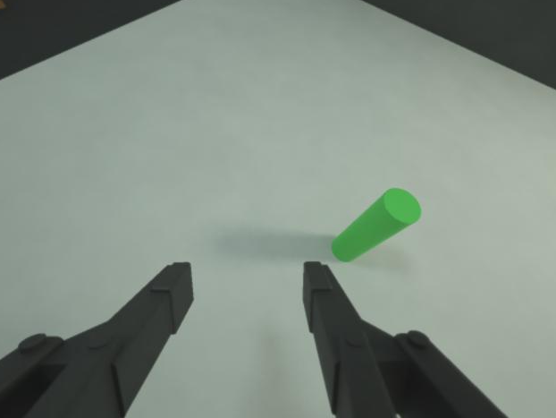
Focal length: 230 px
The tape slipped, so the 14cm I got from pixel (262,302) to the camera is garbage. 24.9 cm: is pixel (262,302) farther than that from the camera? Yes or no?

No.

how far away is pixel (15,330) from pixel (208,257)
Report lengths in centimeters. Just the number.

13.1

